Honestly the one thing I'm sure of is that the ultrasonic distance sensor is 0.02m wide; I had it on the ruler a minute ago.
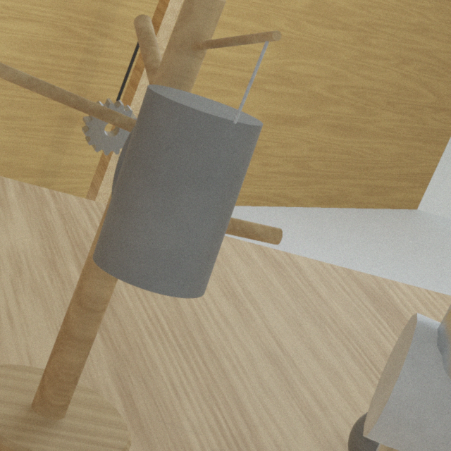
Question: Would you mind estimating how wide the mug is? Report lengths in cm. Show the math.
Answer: Depth ≈ 64.1 cm
Edges: (115, 172), (232, 213)
Size in the image = √((232 − 115)² + (213 − 172)²) = 124 px
Focal length ≈ 1200 px
True size = depth × size in the image / focal length = 64.1 × 124 / 1200 = 6.6 cm
